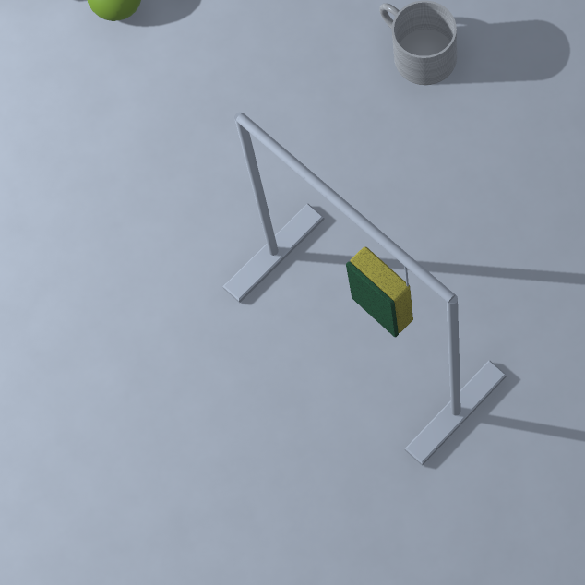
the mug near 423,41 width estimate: 0.09 m.
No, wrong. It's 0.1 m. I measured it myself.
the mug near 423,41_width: 0.1 m.
